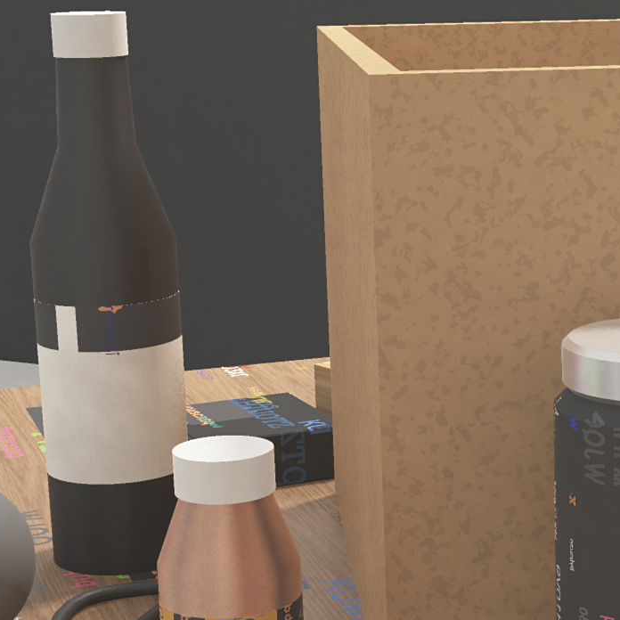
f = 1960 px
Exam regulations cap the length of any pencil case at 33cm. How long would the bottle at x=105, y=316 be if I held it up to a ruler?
23.2cm
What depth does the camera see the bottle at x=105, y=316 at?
79.8cm
